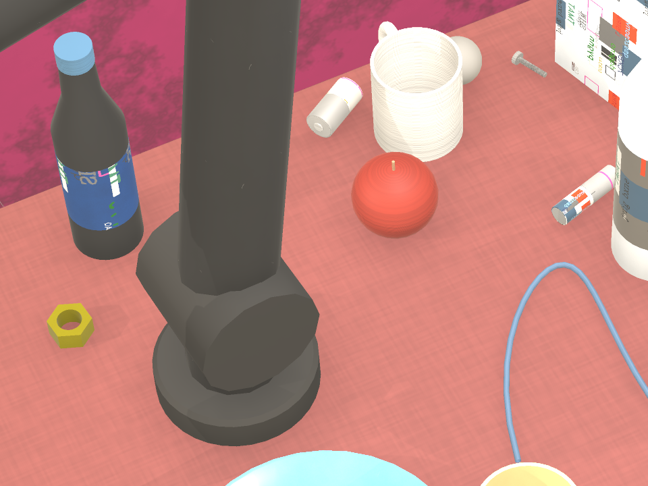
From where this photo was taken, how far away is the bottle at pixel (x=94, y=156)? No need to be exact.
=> ~204 cm
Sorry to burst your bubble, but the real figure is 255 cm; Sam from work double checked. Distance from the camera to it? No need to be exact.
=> 255 cm
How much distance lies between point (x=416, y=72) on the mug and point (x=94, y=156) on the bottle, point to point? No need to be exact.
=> ~40 cm
